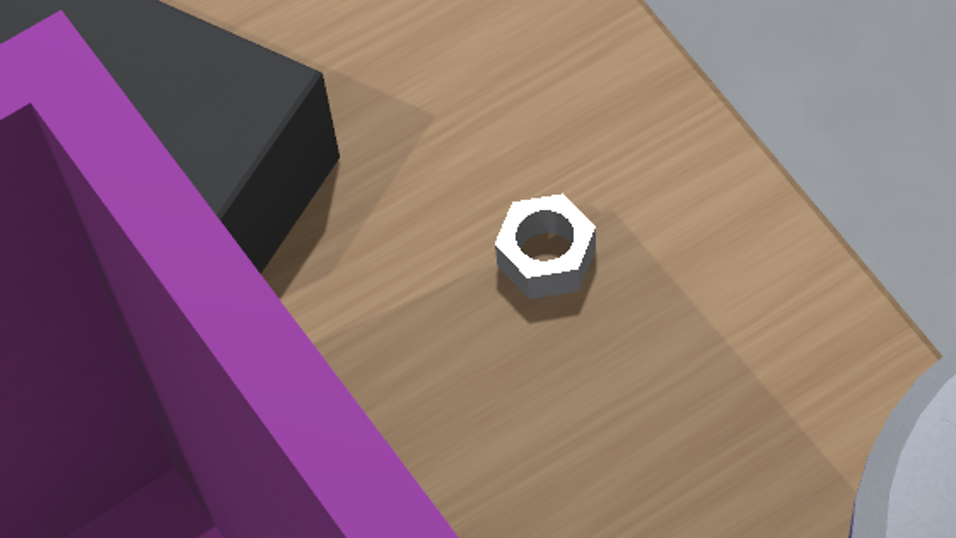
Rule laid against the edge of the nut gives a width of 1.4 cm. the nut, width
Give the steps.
True size ≈ 1.4 cm, as given
No estimate is needed, so the answer is 1.4 cm.
